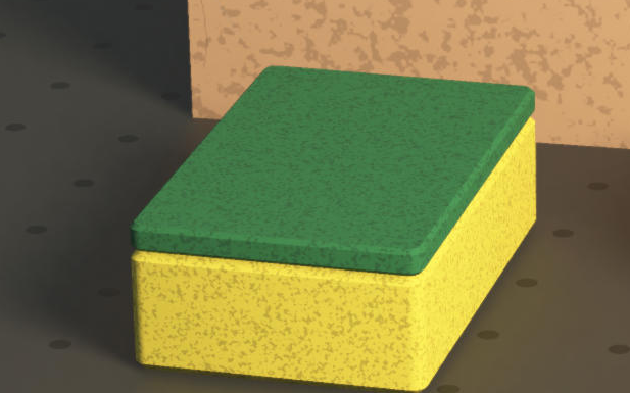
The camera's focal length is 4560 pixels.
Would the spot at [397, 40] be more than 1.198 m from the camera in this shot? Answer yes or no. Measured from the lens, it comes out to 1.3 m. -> Yes.
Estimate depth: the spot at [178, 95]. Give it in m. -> 1.343 m from the camera.
